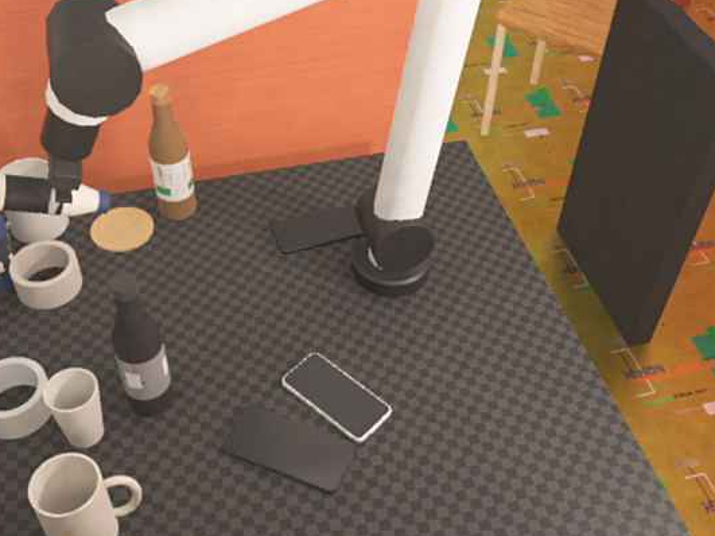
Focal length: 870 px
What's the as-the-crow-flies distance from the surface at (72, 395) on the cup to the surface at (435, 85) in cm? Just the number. 60
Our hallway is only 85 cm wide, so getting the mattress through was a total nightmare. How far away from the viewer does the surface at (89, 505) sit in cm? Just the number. 93.2
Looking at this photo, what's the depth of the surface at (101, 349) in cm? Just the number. 121.5
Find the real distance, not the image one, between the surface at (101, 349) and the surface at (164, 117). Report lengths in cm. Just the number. 34.9
